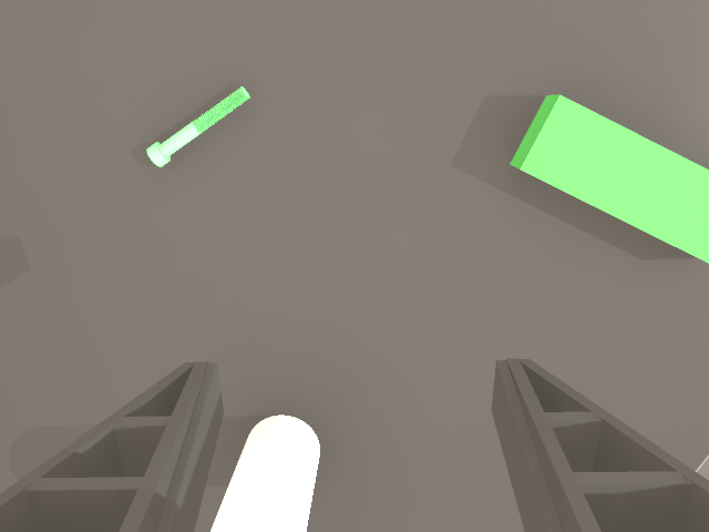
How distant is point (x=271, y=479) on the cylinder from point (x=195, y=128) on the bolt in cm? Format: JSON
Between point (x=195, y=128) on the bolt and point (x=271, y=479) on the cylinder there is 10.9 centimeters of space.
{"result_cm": 10.9}

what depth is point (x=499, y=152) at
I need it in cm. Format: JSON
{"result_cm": 22.3}

